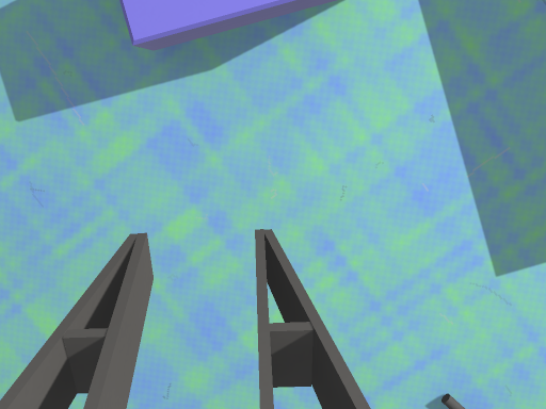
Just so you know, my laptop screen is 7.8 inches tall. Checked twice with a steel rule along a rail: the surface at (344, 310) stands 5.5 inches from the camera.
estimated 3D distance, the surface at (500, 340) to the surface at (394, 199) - 1.7 inches.
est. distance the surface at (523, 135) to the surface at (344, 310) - 2.3 inches.
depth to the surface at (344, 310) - 5.5 inches.
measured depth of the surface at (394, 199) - 5.3 inches.
